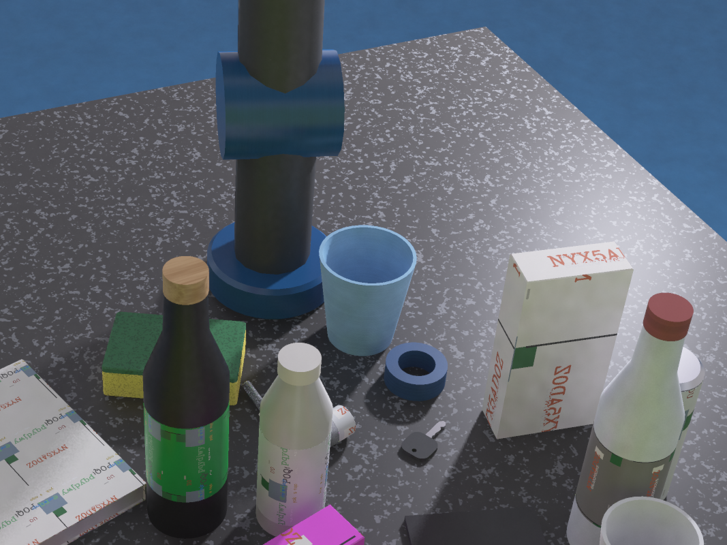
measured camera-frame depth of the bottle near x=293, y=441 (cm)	95
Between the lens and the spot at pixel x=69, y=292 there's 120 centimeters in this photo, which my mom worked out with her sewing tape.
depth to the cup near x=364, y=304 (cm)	112
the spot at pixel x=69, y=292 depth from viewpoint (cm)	120
